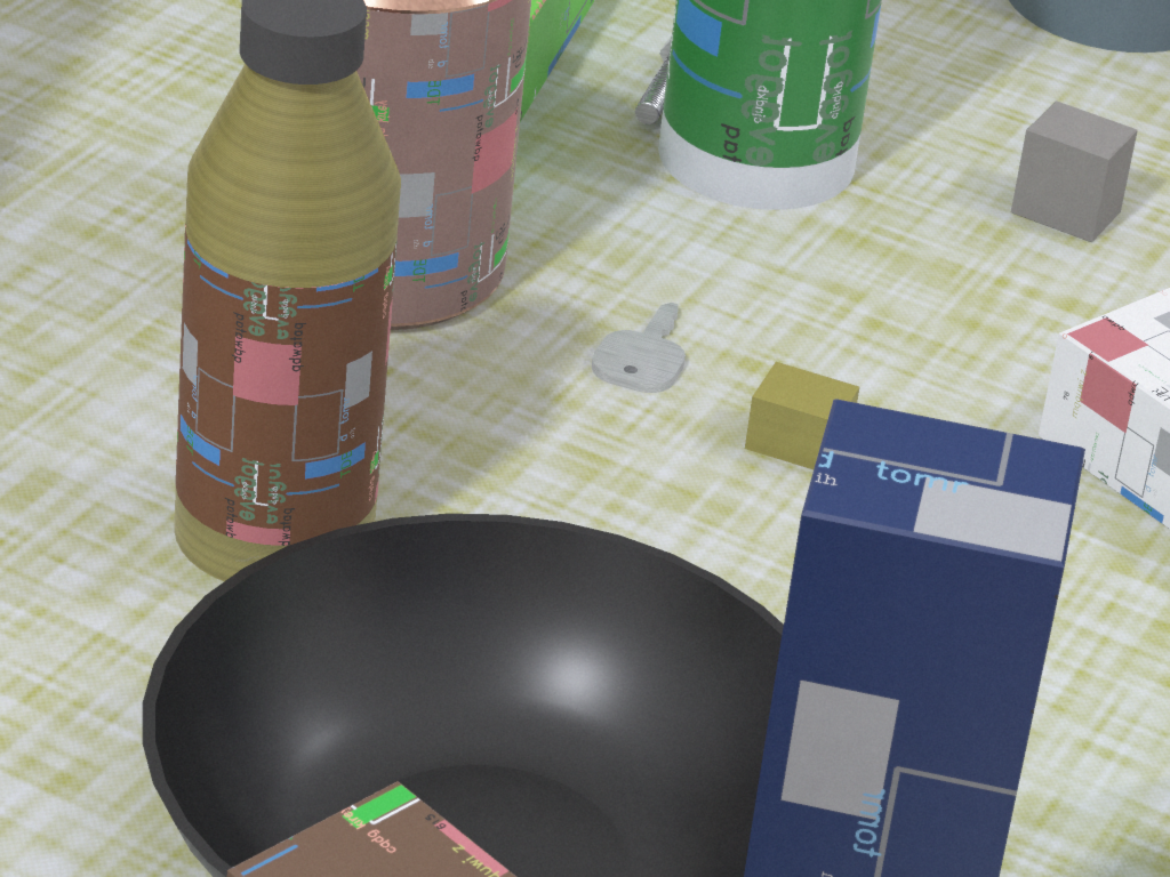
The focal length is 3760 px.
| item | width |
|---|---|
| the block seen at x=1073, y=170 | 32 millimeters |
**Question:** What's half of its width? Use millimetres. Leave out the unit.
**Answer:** 16

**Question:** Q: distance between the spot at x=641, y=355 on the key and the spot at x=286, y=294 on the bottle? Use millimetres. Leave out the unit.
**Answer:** 163

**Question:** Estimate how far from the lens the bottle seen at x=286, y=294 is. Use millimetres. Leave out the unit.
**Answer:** 844

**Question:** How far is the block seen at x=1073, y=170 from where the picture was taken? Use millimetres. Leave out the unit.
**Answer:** 1049

